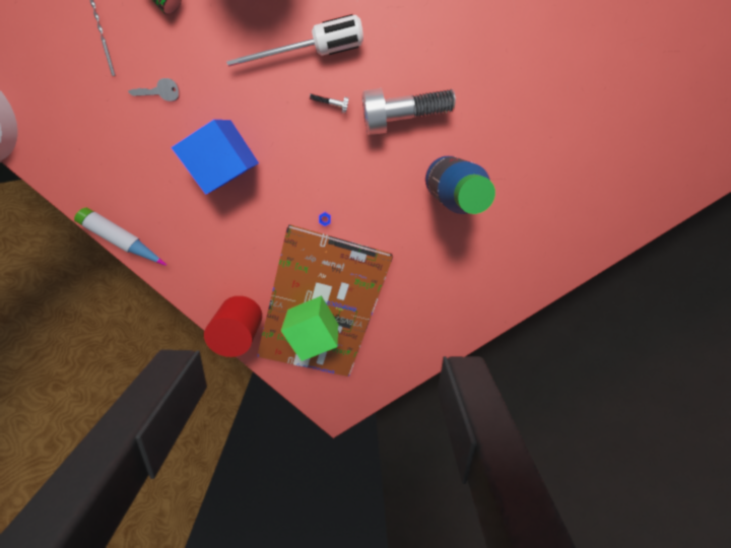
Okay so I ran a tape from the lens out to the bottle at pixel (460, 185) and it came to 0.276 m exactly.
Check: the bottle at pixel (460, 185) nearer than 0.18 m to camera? no
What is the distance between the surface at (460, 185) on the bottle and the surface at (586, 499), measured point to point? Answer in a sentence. It comes to 0.376 m.
